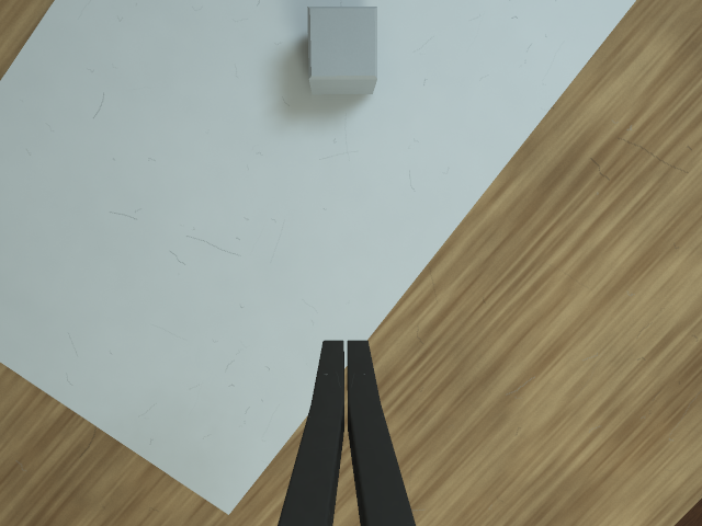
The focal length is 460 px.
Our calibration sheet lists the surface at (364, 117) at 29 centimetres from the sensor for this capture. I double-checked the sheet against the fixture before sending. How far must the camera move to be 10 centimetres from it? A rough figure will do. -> That comes to 19 centimetres.
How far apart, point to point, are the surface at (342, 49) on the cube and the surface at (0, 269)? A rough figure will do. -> I get 25 centimetres.
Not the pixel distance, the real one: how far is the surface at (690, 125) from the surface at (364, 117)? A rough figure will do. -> Straight line: 21 centimetres.
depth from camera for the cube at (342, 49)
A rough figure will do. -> The camera is 25 centimetres from the cube at (342, 49).
